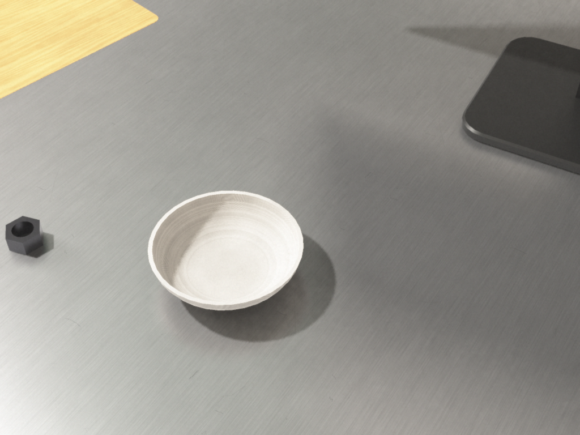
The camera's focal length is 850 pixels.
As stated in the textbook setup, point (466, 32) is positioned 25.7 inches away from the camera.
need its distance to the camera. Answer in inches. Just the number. 25.7
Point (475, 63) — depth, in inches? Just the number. 24.5
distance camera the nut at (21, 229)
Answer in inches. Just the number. 19.7
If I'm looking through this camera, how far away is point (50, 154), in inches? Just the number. 21.8
